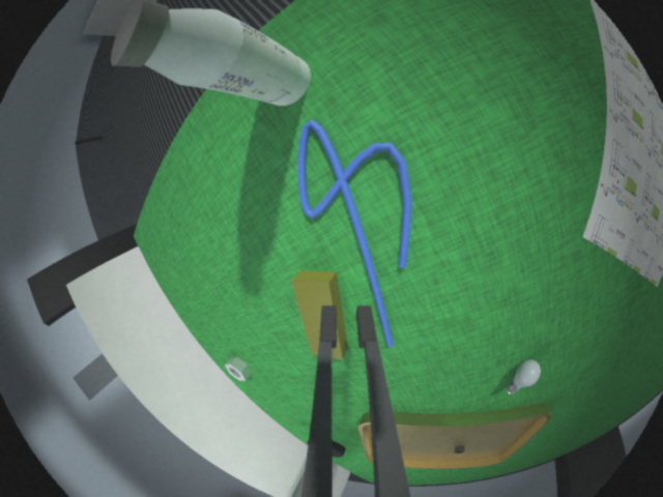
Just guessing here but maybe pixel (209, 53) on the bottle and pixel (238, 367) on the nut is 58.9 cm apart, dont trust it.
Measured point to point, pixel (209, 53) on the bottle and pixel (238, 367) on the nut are 38.2 cm apart.
